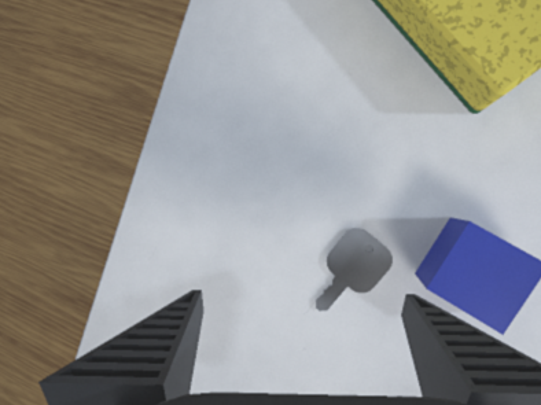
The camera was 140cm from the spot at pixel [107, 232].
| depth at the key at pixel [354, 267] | 25.5cm |
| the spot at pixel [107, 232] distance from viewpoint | 140cm |
